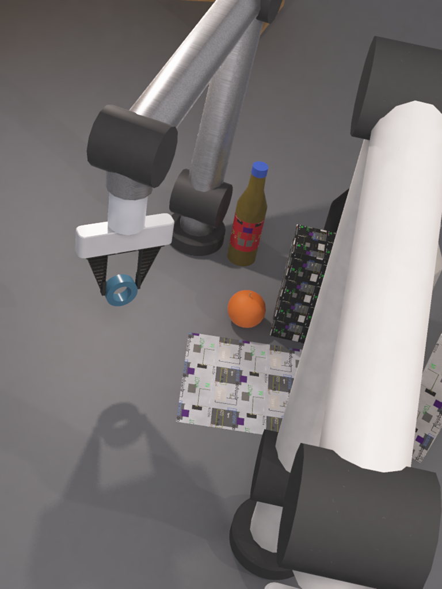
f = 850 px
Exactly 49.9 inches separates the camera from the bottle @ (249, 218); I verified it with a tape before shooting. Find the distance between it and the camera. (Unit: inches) 49.9 inches.
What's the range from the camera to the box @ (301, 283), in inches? Approx. 45.5 inches.
